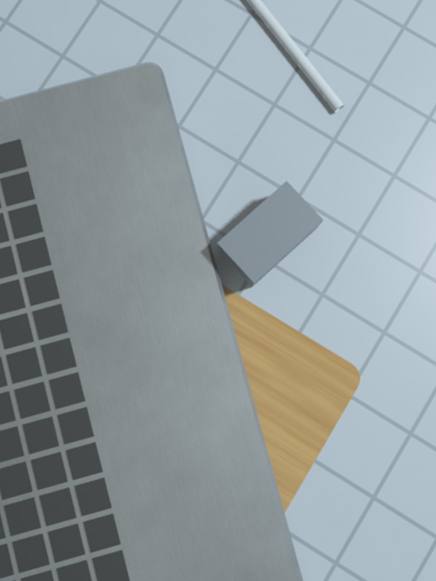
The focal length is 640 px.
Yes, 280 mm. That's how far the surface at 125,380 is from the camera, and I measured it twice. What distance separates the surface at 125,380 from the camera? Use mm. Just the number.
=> 280
